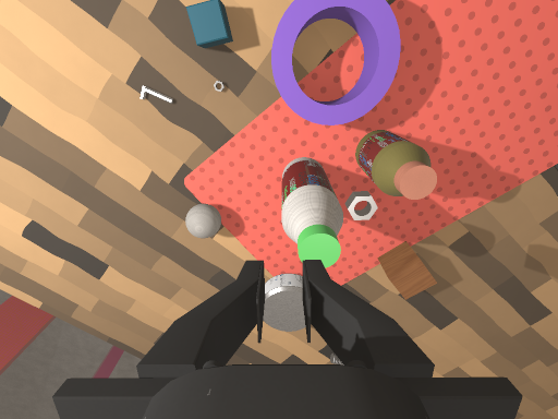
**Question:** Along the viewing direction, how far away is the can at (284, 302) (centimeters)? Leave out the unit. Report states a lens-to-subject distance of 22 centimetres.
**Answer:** 22

